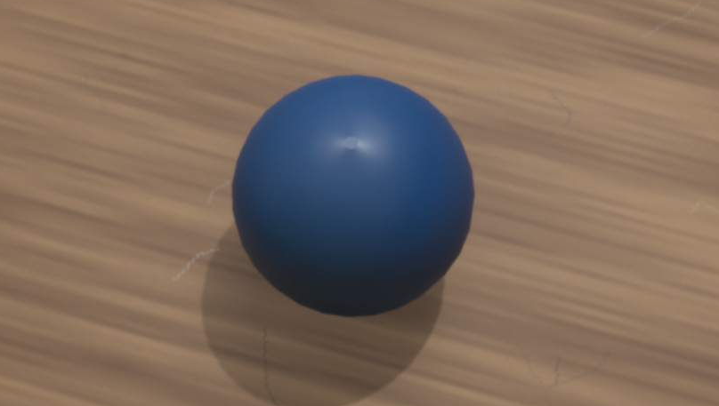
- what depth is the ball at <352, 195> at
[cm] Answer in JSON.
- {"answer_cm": 32.4}
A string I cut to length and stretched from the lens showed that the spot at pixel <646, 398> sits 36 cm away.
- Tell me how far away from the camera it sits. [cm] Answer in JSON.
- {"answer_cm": 36}
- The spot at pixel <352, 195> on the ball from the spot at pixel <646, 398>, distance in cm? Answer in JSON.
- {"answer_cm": 9.3}
